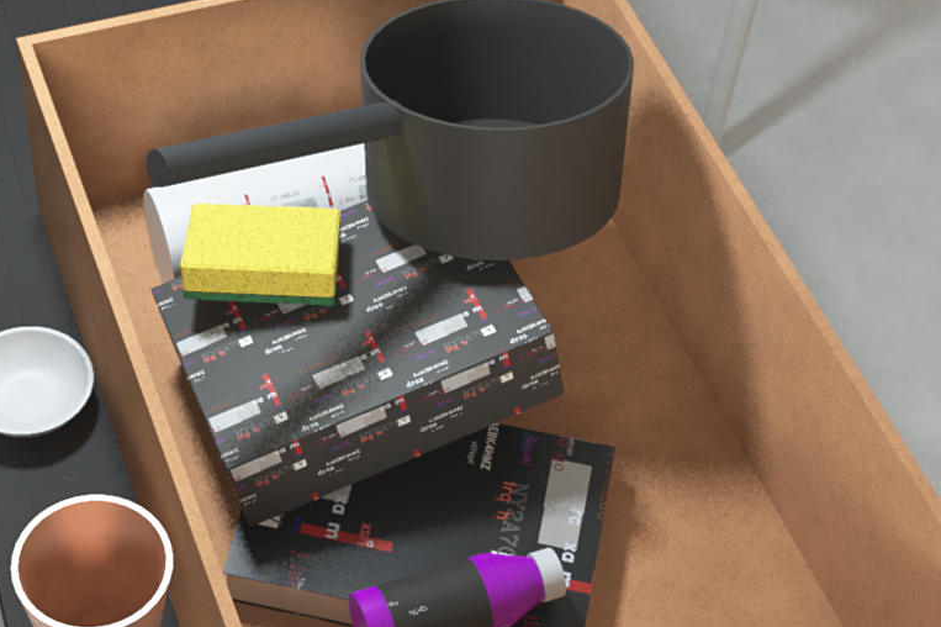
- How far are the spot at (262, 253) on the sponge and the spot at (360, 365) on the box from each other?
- 9.4 centimeters
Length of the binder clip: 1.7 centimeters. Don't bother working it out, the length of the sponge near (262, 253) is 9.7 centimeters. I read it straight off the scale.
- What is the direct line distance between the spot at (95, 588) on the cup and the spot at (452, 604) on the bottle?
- 22.5 centimeters
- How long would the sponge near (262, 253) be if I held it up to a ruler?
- 9.7 centimeters
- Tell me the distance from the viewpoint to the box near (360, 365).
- 121.5 centimeters
